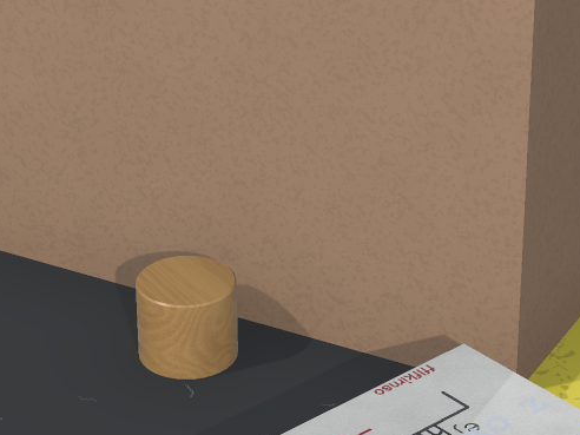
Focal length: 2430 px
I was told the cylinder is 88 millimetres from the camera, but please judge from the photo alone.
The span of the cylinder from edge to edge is 38 millimetres.
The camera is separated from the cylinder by 901 millimetres.
